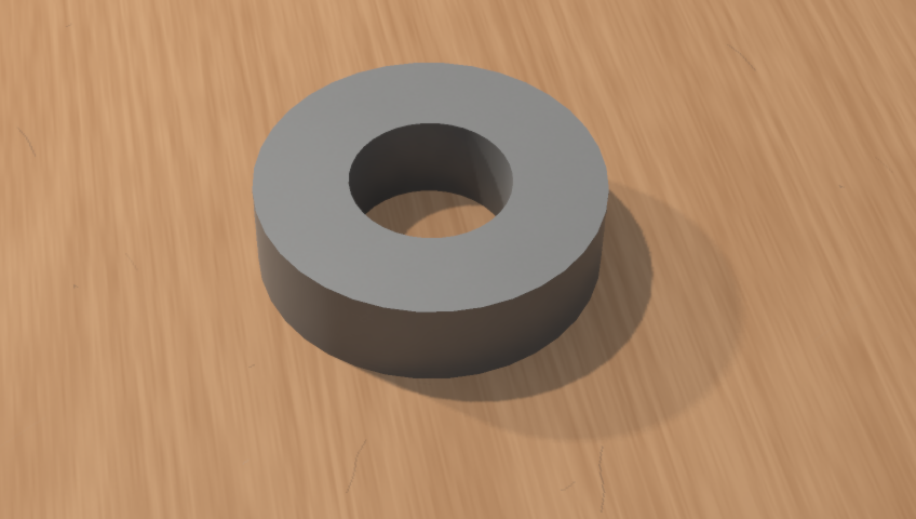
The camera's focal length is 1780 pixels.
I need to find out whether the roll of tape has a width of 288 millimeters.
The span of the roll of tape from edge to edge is 66 millimeters.
